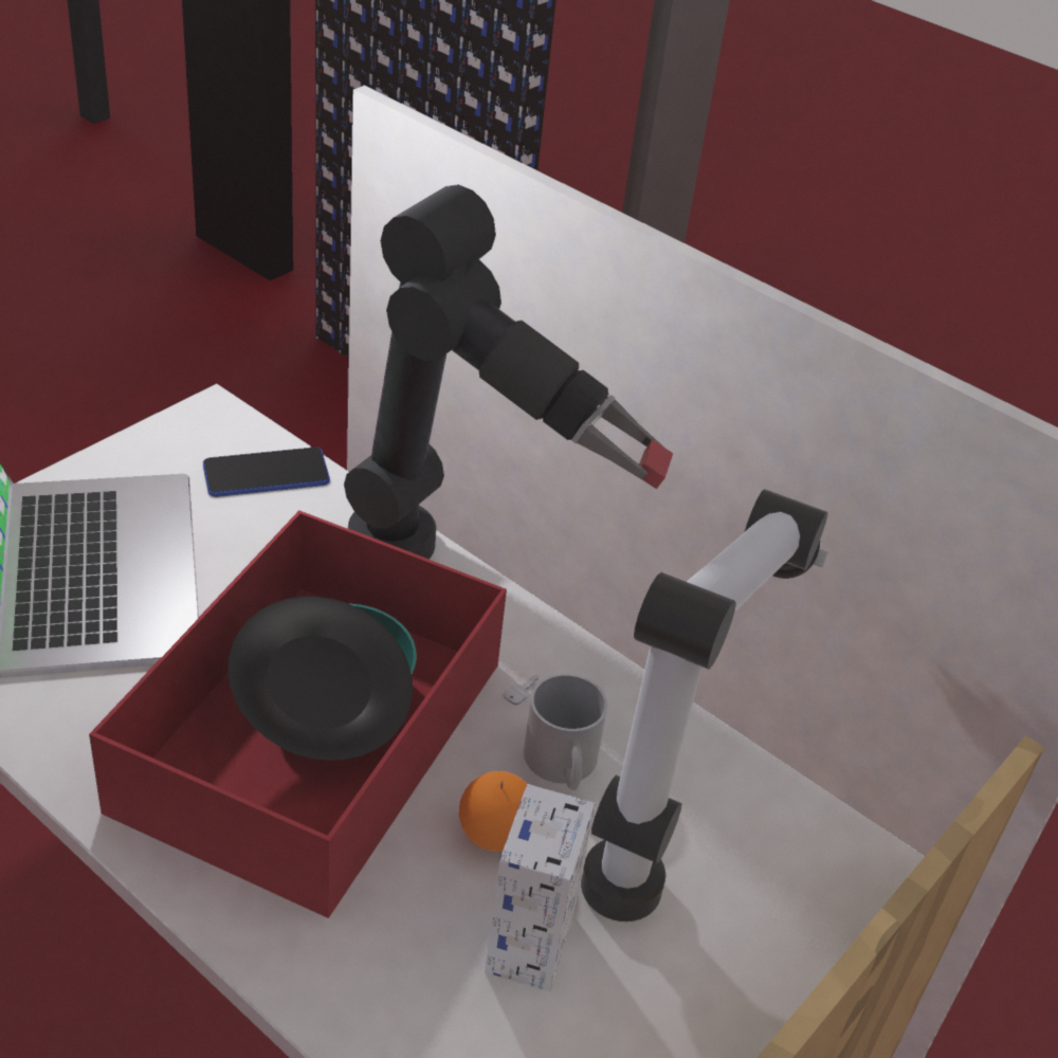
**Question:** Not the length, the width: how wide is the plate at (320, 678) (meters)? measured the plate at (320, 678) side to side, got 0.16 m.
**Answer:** 0.16

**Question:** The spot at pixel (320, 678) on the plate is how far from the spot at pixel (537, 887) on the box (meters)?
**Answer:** 0.31

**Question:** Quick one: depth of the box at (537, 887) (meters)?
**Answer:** 1.06

